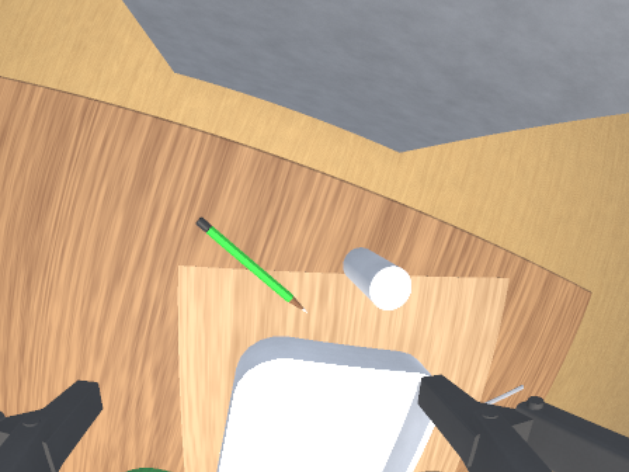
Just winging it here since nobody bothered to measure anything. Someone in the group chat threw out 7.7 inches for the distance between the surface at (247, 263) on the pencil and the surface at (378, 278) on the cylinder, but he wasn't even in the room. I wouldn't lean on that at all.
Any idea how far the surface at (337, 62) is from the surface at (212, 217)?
20.3 inches
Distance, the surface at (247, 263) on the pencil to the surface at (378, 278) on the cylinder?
4.4 inches
